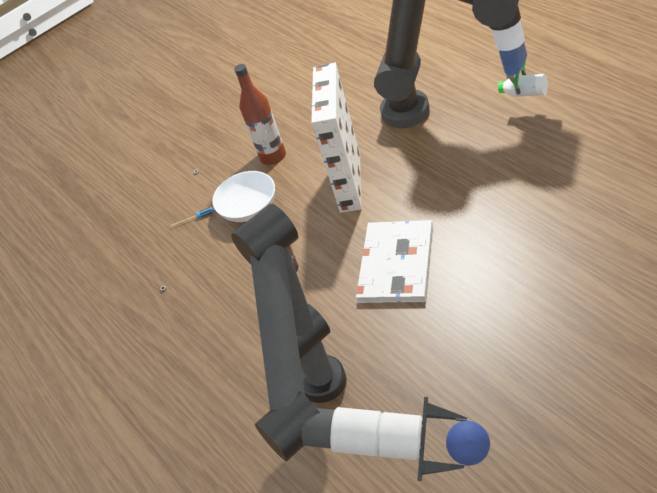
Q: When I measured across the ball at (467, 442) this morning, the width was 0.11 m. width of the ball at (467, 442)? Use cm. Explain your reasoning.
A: Real size = 11.0 cm, as given
So the width is 11.0 cm.
